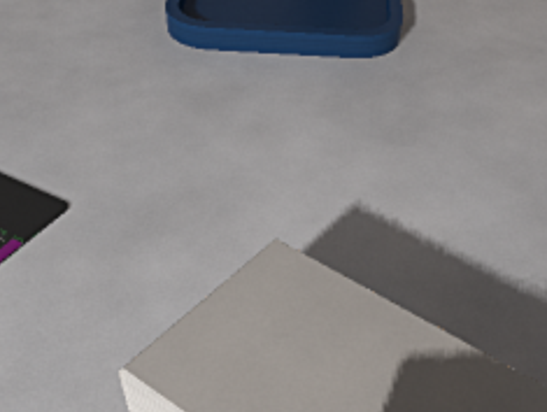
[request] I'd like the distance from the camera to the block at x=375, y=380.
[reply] Around 0.153m.
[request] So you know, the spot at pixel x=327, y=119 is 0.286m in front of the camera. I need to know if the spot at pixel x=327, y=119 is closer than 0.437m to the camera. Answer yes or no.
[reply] Yes.
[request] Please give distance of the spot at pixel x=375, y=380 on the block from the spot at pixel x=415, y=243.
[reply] Around 0.087m.
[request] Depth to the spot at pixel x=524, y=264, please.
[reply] Around 0.225m.
